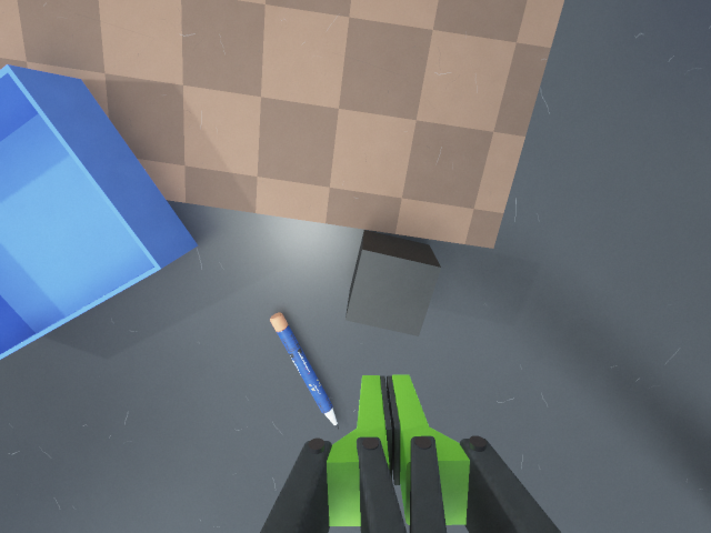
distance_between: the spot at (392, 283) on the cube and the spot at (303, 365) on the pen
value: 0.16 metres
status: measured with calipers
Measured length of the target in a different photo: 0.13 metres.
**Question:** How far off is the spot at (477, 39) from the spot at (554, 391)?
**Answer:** ~0.37 metres.

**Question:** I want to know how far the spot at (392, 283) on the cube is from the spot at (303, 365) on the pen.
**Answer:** 0.16 metres.

